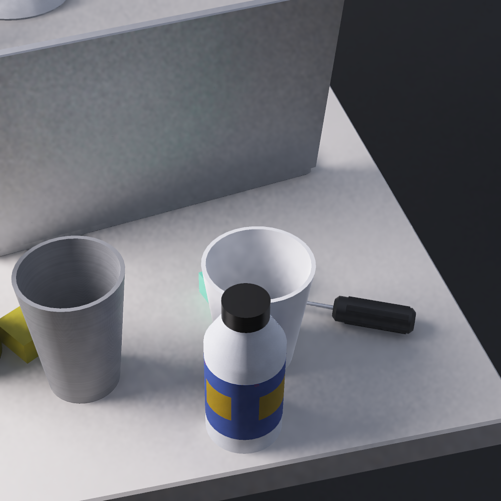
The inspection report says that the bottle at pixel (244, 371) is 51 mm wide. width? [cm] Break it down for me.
Real size = 5.1 cm (from the question)
So the width is 5.1 cm.
